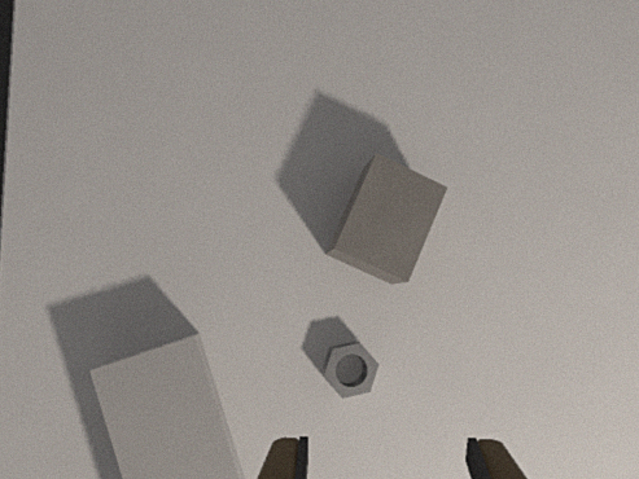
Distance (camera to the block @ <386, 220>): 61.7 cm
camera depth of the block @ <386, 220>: 61.7 cm.
